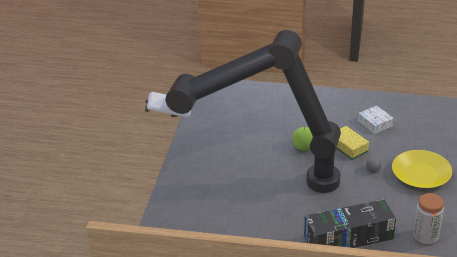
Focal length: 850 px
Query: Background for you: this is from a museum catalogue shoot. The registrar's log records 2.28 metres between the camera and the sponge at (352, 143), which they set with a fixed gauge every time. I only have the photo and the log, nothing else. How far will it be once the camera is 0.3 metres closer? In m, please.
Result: 1.98 metres
